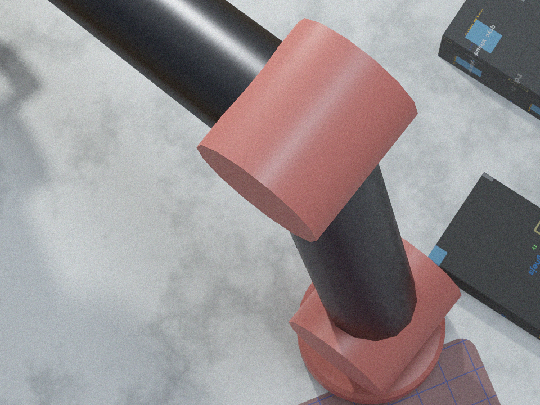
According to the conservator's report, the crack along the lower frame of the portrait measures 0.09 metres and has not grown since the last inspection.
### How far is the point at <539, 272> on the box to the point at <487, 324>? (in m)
0.07 metres

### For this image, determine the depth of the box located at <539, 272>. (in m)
2 metres

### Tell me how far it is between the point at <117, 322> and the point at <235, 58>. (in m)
0.59 metres

